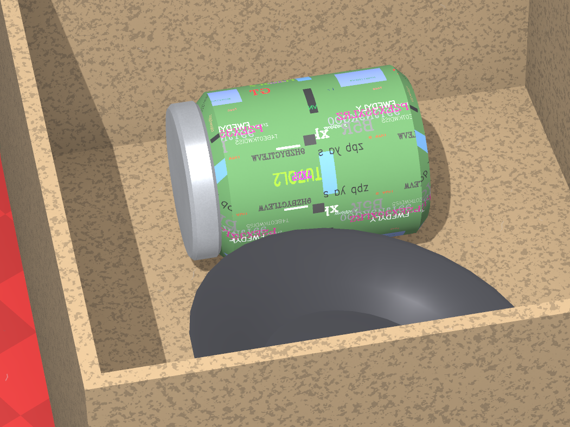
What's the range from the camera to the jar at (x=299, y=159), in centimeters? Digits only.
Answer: 140
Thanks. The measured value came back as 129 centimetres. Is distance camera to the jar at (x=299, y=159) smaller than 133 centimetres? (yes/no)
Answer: Yes
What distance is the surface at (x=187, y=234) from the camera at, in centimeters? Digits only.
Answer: 132
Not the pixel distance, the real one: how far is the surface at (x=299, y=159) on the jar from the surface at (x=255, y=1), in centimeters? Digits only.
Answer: 11
